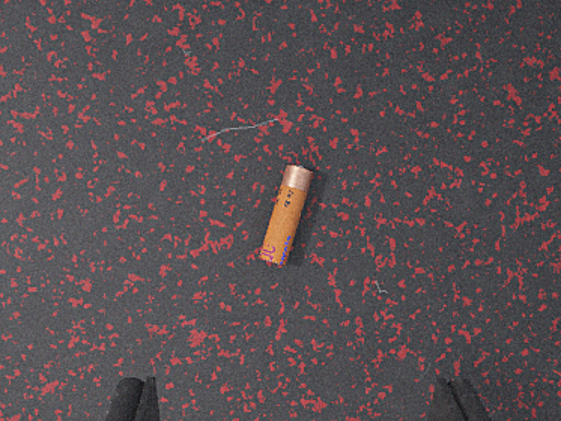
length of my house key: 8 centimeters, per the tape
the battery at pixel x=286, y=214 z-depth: 26 centimeters.
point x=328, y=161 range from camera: 27 centimeters.
